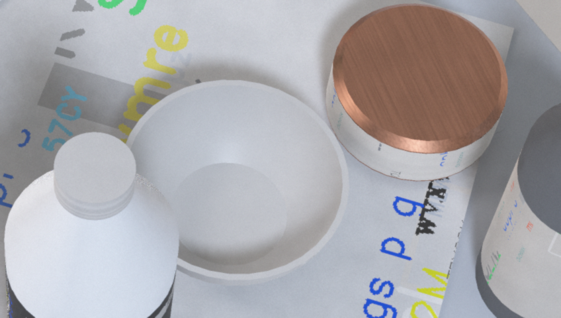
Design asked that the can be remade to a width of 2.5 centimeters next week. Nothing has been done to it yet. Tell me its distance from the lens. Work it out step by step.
Physical size ≈ 8.3 cm
Opposite edges: (331, 71), (501, 113)
Size in the image = √((501 − 331)² + (113 − 71)²) = 175 px
Focal length ≈ 1890 px
Depth = focal length × physical size / size in the image = 1890 × 8.3 / 175 = 89.6 cm
